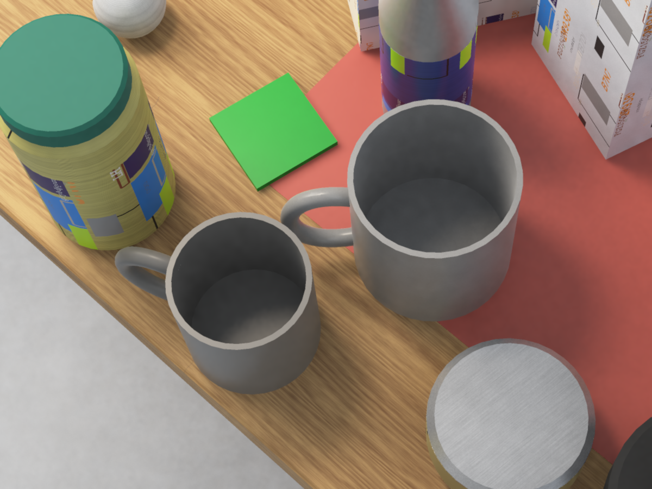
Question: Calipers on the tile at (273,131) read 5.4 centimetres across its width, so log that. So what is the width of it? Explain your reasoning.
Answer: Real size = 5.4 cm, as given
There's nothing to calculate: the width is 5.4 cm.
